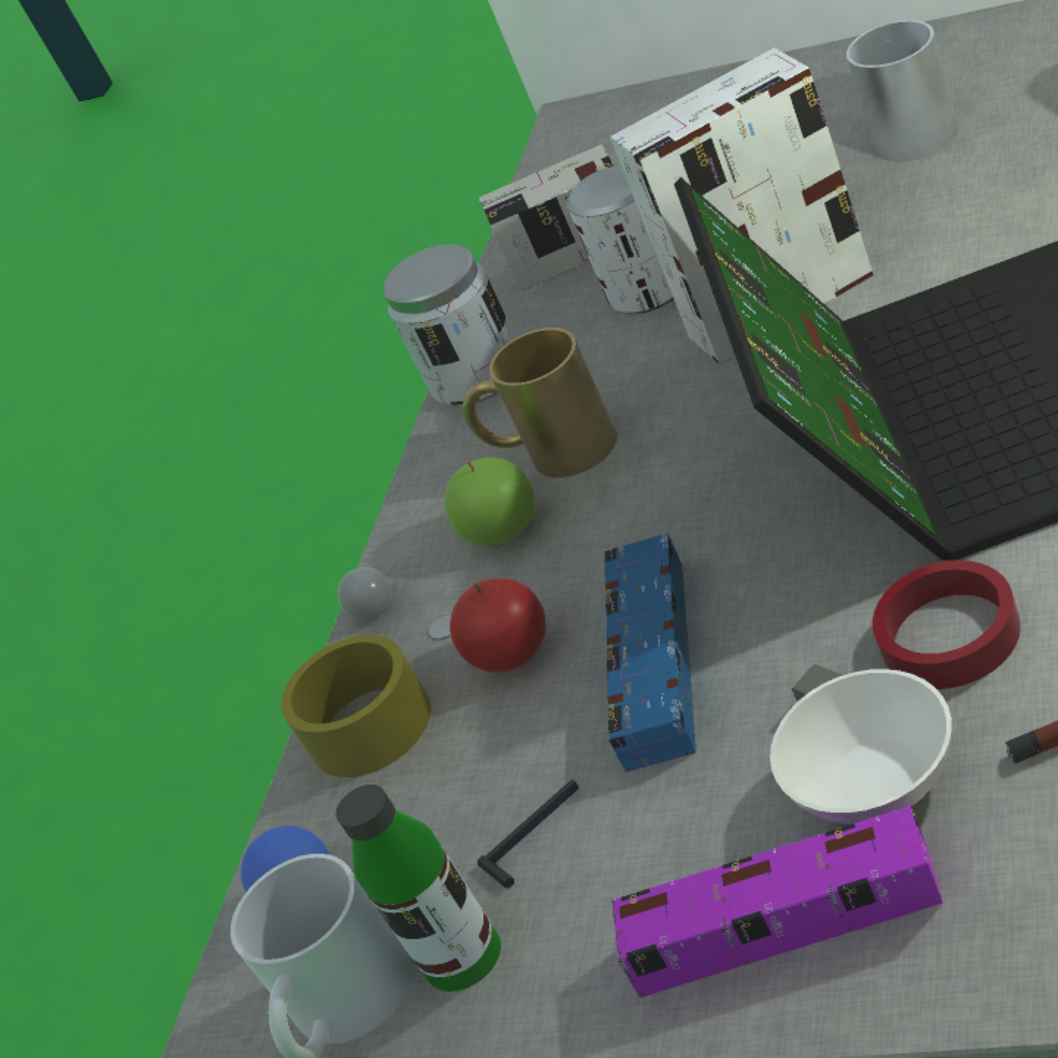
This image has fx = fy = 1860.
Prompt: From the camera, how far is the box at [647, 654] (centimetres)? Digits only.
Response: 124

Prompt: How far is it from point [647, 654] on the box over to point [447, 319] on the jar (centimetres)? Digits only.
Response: 43

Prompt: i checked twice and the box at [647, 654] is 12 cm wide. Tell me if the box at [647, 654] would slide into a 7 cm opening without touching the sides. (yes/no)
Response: No.

